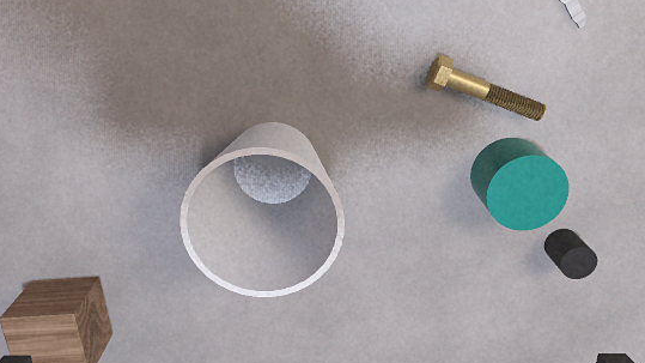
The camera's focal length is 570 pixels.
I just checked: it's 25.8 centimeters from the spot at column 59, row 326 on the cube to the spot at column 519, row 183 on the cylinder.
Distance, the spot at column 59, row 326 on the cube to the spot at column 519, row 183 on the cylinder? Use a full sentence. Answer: From the spot at column 59, row 326 on the cube to the spot at column 519, row 183 on the cylinder it is 25.8 centimeters.
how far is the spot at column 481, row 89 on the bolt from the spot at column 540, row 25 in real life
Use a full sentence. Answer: Measured in 3D, the distance from the spot at column 481, row 89 on the bolt to the spot at column 540, row 25 is 4.5 centimeters.
